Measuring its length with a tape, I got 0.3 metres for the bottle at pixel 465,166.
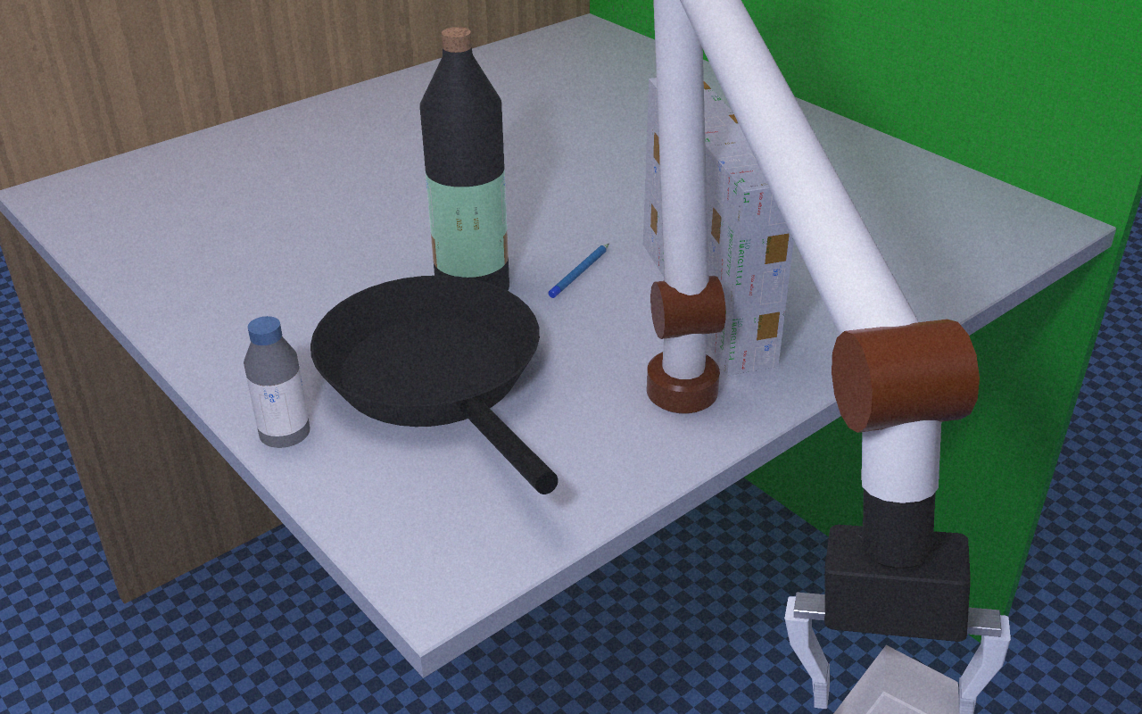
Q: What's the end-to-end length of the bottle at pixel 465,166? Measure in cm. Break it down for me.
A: True span = 30.0 cm (as stated)
Answer: 30.0 cm
